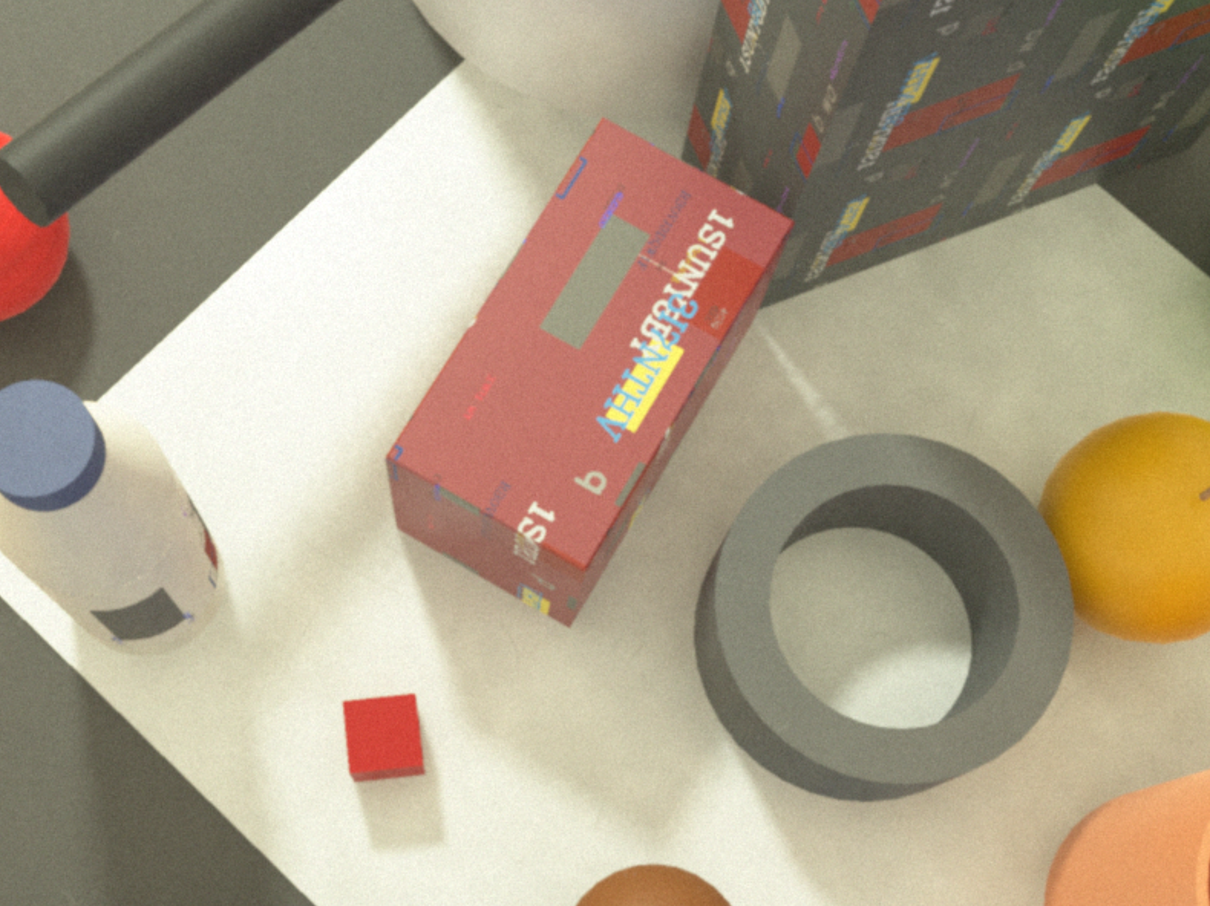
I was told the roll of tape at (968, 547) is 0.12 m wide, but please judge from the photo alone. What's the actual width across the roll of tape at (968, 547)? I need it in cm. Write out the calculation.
Distance from the camera ≈ 50.3 cm
Edge pixels: (710, 700), (1048, 531)
Span in the image = √((1048 - 710)² + (700 - 531)²) = 378 px
Focal length ≈ 1610 px
Physical span = distance from the camera · span in the image / focal length = 50.3 · 378 / 1610 = 11.8 cm
